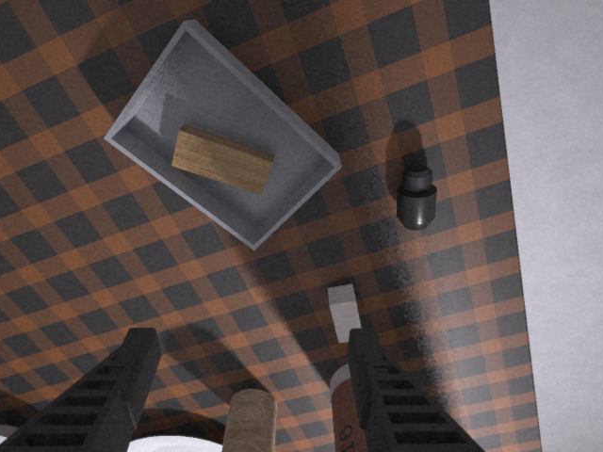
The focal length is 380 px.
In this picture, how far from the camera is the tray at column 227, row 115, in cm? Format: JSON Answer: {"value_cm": 22.7}
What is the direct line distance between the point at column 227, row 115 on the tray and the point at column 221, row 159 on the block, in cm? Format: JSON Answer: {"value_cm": 2.6}
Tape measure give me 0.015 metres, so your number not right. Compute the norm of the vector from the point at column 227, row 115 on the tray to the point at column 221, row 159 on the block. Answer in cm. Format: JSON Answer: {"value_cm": 1.5}
